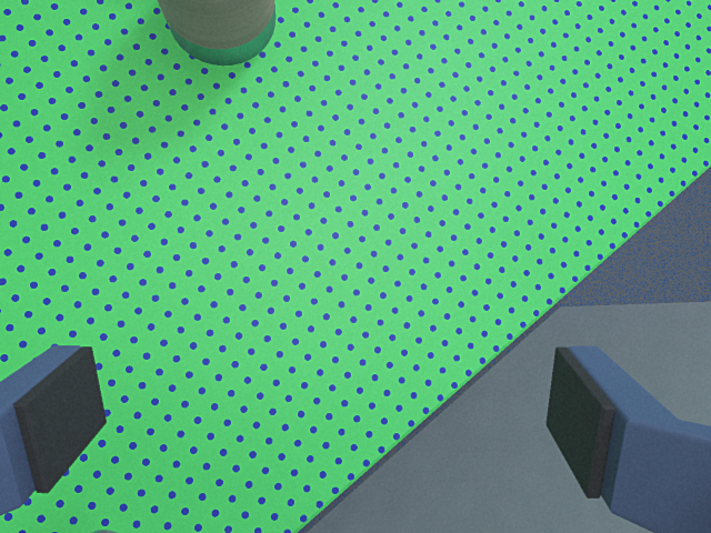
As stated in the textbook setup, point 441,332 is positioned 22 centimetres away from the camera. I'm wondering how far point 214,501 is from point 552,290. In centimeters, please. Straight line: 17.3 centimetres.
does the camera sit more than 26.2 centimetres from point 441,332 No.
